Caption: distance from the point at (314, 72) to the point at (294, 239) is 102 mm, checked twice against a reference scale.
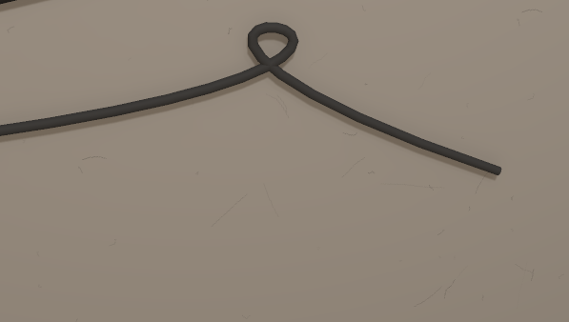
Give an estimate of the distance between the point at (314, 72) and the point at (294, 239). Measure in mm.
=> 102 mm
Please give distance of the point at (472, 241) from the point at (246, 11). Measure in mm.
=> 202 mm
